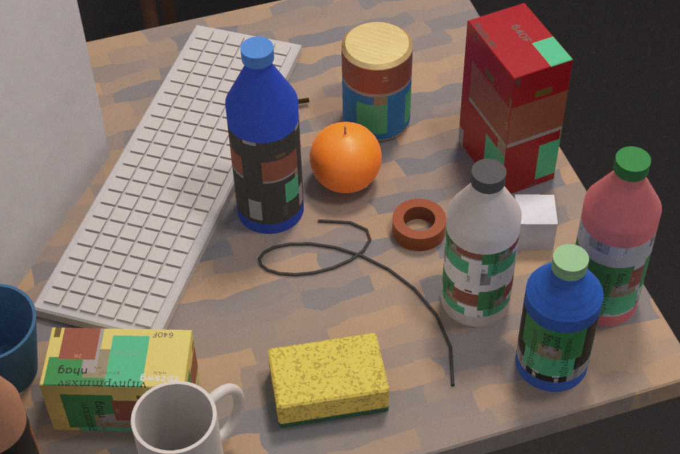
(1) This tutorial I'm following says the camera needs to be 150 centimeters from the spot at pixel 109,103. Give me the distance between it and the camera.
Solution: roughly 142.4 centimeters
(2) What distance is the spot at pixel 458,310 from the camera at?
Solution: roughly 120.5 centimeters
